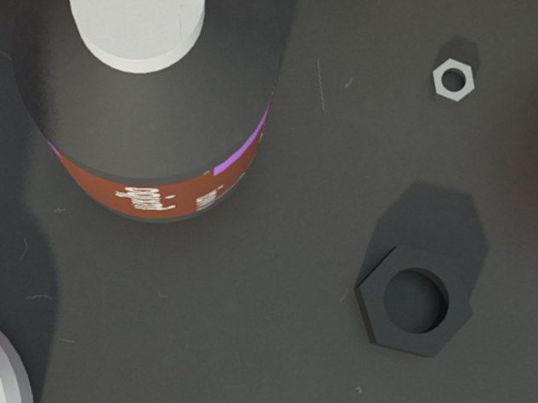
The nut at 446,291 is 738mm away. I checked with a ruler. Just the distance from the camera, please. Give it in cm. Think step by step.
Distance = 73.8 cm, as given
There's nothing to calculate: the depth is 73.8 cm.
